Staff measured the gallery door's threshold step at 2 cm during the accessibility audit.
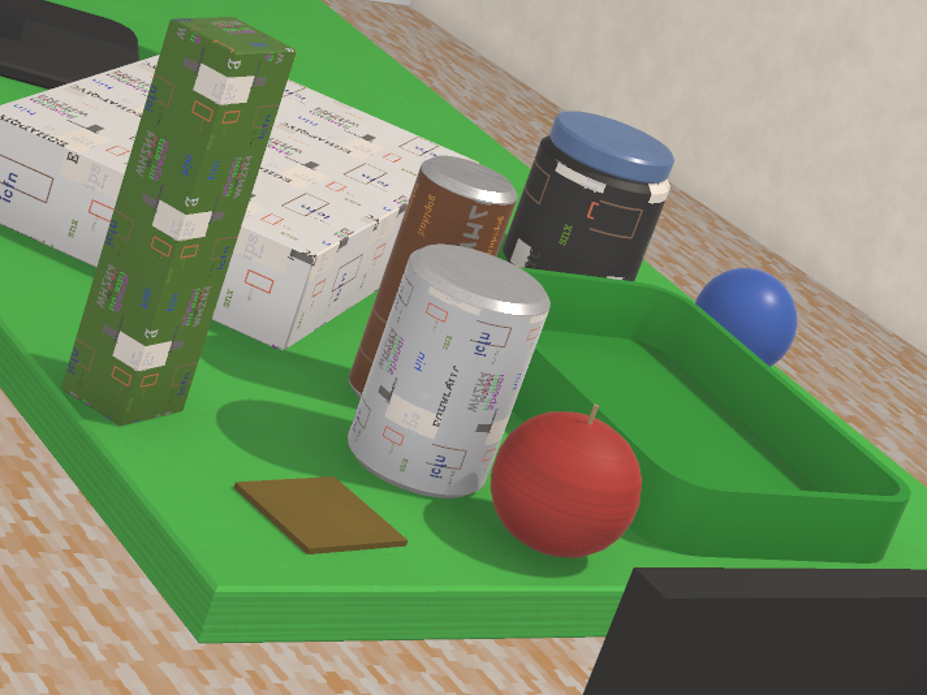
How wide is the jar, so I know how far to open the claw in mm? 86 mm
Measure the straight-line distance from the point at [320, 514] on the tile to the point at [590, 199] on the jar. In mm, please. 447 mm
